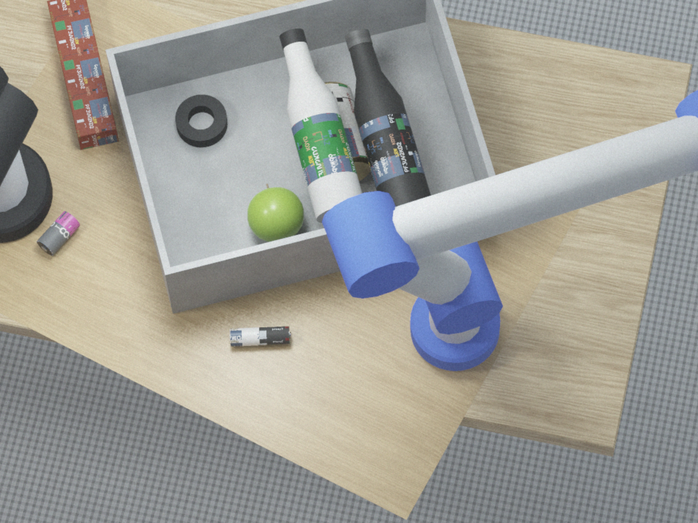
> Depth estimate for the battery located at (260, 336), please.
3.55 m
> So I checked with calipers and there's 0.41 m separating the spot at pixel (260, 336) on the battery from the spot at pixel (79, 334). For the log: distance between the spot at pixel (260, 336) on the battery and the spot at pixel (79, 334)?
0.41 m
